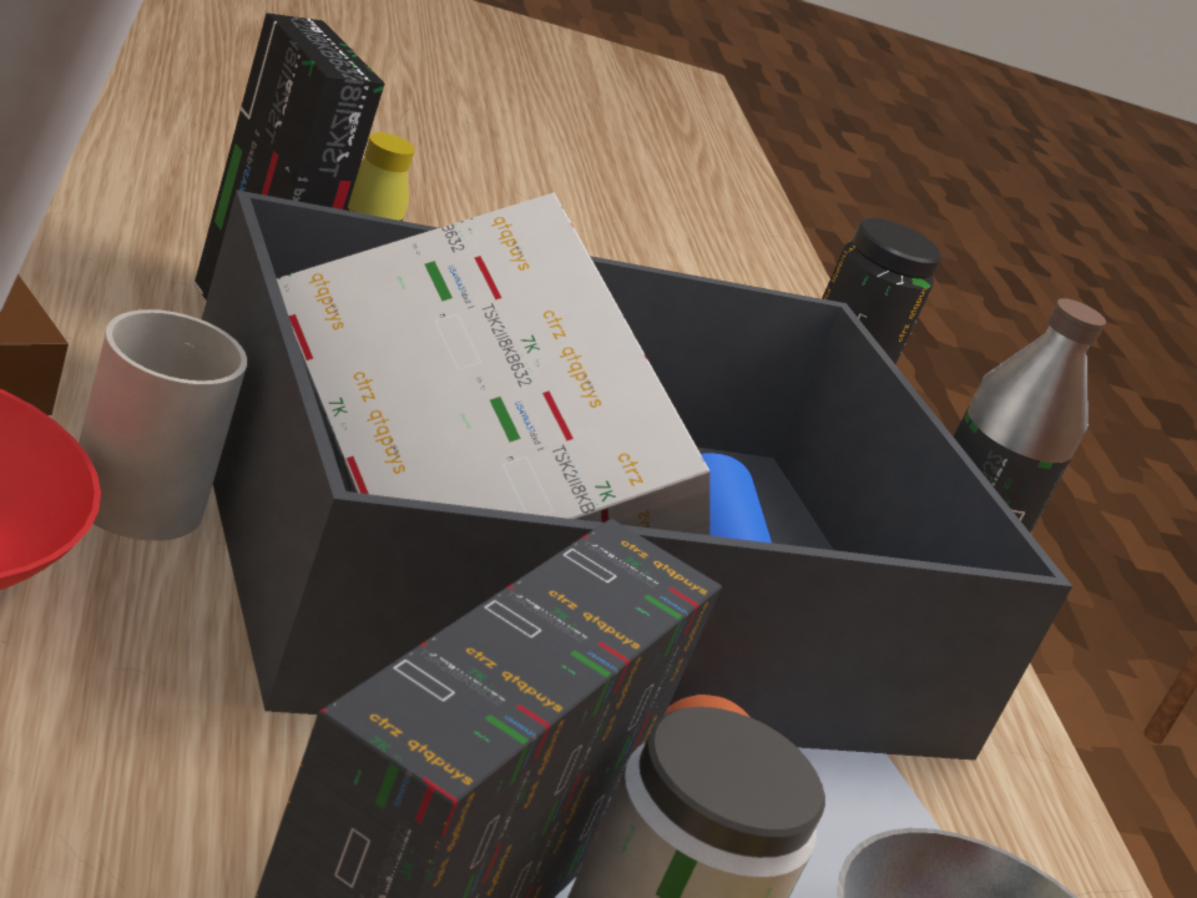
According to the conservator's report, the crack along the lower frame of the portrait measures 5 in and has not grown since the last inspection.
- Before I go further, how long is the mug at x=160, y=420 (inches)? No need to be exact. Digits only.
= 5
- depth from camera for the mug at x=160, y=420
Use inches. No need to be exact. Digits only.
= 36
